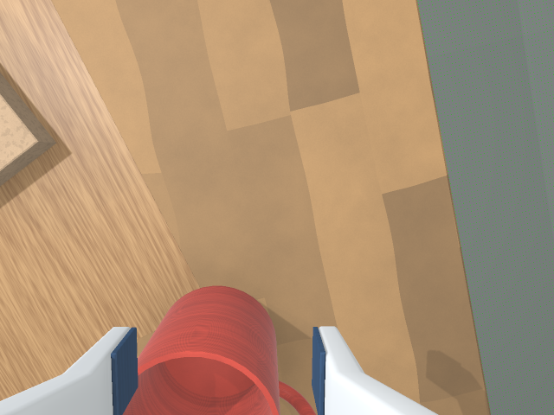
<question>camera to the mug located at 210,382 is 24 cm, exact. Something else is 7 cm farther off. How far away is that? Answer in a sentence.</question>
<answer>That would be 31 cm.</answer>
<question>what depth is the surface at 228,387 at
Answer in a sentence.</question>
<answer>It's 24.1 cm away.</answer>
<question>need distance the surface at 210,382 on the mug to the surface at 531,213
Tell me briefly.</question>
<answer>Straight line: 86.9 cm.</answer>
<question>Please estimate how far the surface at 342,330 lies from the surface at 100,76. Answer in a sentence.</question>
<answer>I get 19.1 cm.</answer>
